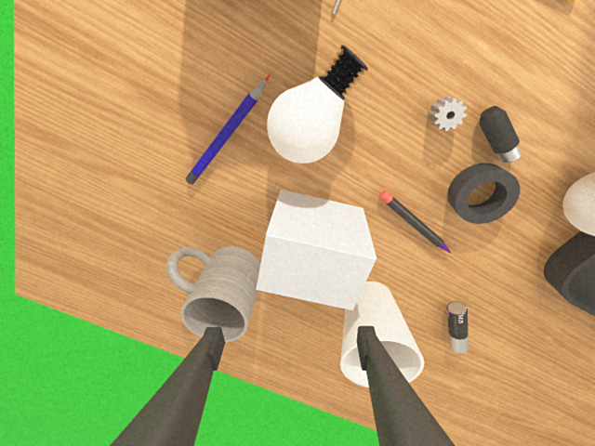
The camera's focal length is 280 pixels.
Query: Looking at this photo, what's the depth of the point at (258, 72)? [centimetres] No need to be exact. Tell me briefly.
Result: About 23 cm.
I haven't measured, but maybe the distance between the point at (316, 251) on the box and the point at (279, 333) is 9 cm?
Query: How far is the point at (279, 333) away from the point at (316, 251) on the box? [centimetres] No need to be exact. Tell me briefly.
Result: Approximately 23 cm.
